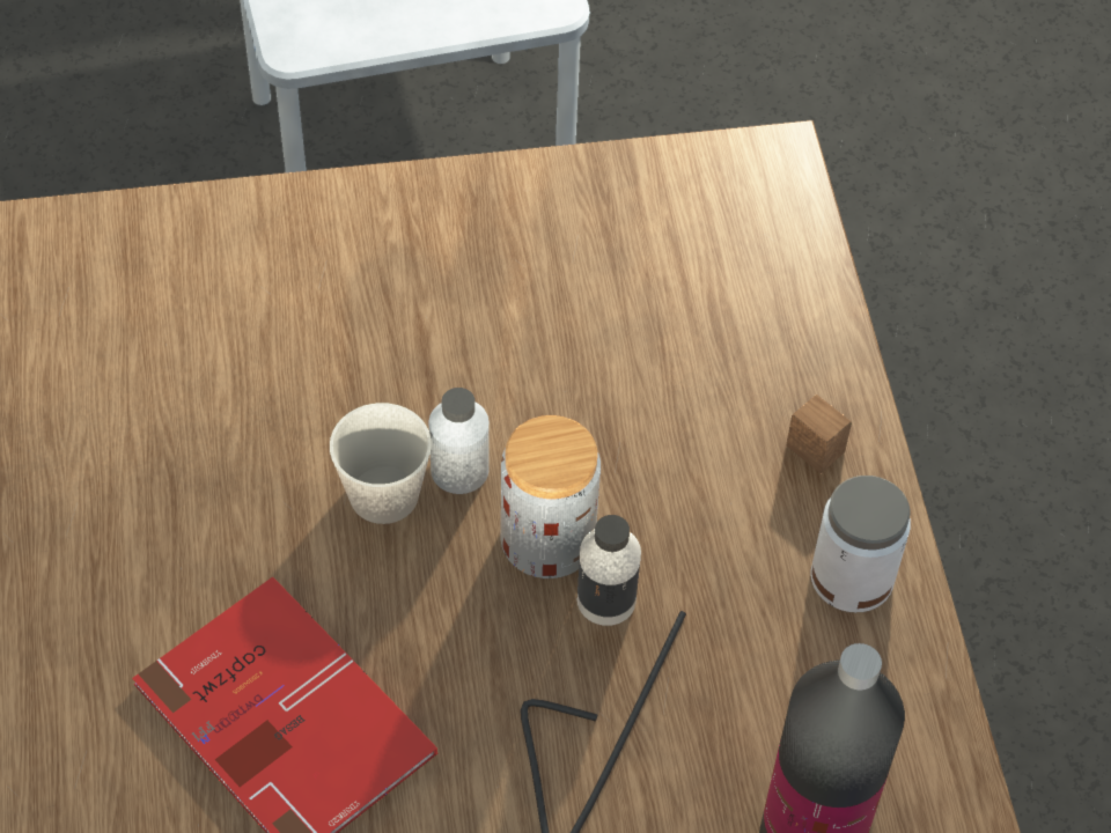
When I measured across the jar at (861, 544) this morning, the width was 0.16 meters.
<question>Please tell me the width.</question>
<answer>0.16 meters.</answer>
